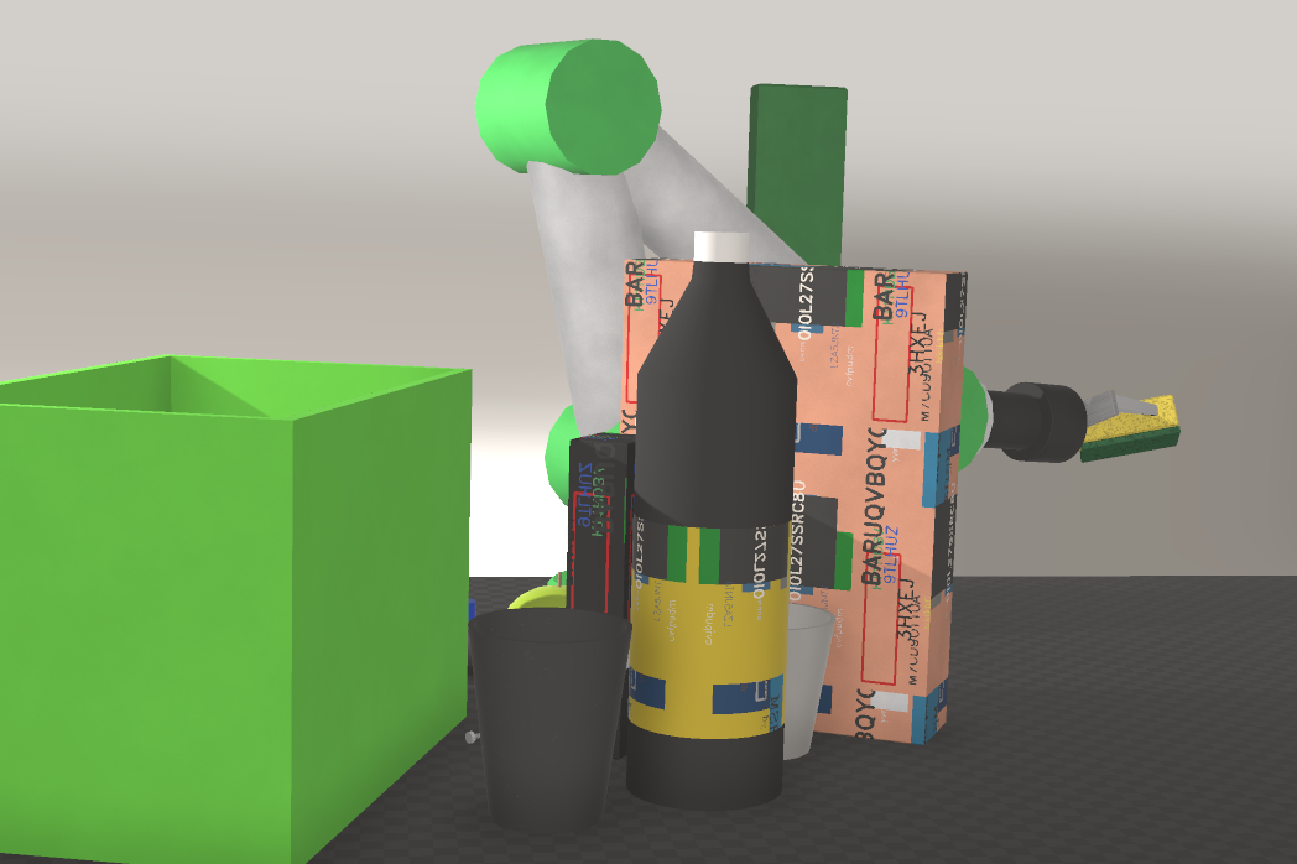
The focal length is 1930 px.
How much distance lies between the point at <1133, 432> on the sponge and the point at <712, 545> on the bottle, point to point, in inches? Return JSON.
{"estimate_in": 32.8}
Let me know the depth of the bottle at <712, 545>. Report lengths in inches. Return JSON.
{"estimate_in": 40.4}
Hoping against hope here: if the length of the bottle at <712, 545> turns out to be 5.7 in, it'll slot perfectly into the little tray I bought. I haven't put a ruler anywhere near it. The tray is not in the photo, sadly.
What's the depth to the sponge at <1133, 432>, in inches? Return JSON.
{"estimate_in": 69.6}
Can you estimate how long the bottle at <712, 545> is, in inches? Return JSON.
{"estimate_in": 12.3}
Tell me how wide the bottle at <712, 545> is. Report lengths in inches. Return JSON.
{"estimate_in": 3.4}
